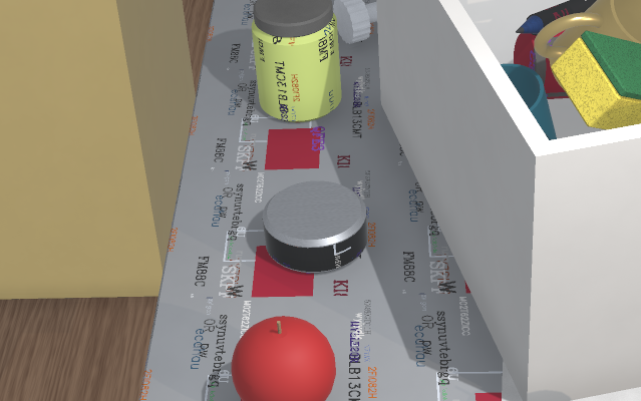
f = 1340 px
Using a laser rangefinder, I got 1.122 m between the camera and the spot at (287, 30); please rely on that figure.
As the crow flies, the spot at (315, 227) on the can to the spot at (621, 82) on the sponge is 0.274 m.
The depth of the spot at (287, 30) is 1.122 m.
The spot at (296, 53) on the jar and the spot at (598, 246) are 0.388 m apart.
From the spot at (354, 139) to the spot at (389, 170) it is 0.055 m.
